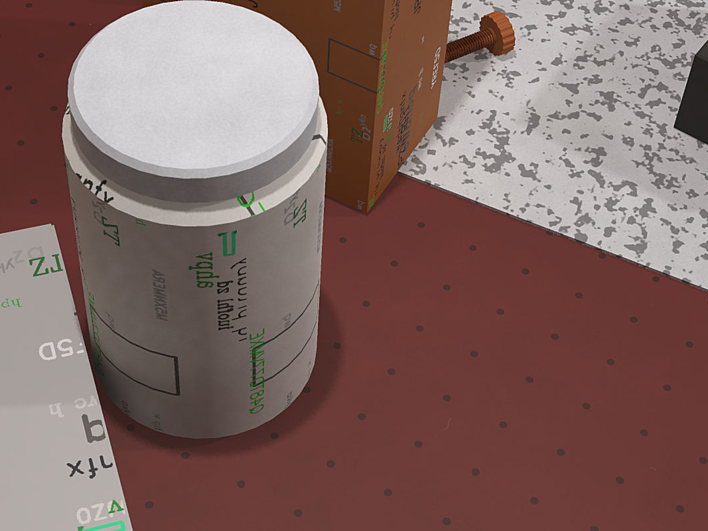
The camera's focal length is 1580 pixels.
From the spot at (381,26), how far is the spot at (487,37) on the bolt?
142 mm
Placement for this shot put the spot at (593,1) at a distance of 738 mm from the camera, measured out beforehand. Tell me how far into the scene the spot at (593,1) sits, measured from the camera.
738 mm
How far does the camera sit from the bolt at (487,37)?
701 mm
